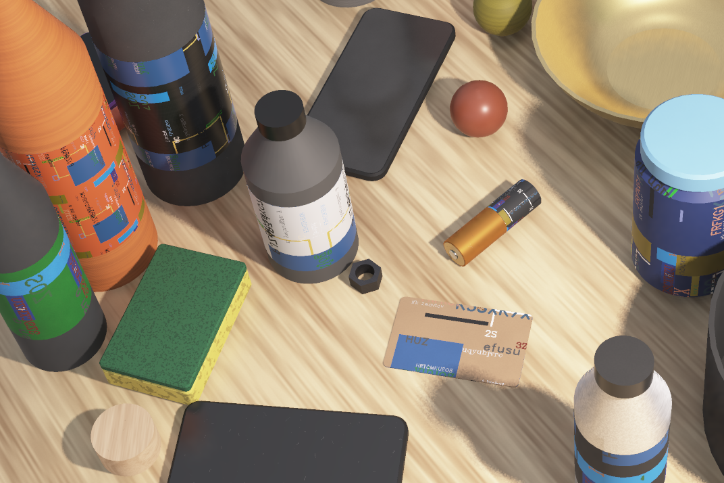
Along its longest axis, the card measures 85 millimetres.
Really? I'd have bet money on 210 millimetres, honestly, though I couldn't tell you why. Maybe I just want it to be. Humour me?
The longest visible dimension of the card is 85 millimetres.
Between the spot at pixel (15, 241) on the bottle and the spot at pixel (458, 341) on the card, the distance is 286 millimetres.
